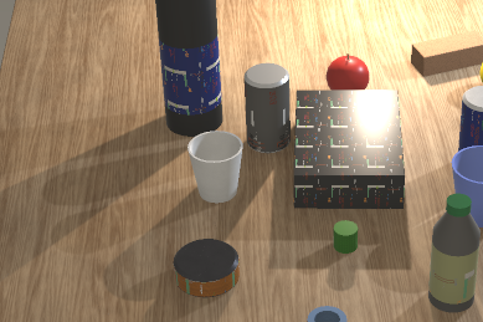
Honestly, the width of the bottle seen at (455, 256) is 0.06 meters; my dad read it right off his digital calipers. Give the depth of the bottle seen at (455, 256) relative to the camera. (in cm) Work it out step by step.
Physical span = 6.0 cm, as given
Opposite edges: (431, 251), (477, 254)
Span in the image = sqrt((477 - 431)^2 + (254 - 251)^2) = 46 px
Focal length: about 1250 px
Distance = focal length * physical span / span in the image = 1250 * 6.0 / 46 = 163.0 cm
